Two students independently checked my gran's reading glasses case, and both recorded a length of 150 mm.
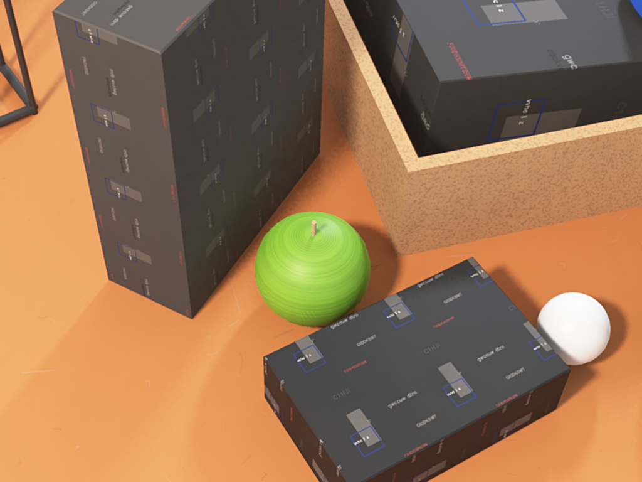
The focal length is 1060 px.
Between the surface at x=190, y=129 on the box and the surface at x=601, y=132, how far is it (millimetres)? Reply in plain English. Straight-line distance, the surface at x=190, y=129 on the box to the surface at x=601, y=132: 245 mm.
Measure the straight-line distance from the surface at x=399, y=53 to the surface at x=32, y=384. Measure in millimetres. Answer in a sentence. In the real scene, the surface at x=399, y=53 and the surface at x=32, y=384 are separated by 305 mm, point to point.
